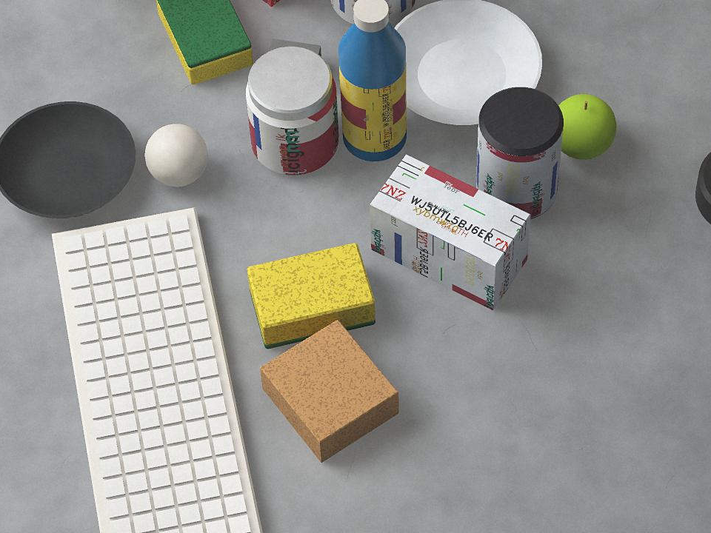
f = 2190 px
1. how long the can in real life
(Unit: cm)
I make the can about 11cm.
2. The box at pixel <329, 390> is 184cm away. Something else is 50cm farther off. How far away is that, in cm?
It works out to 234cm.
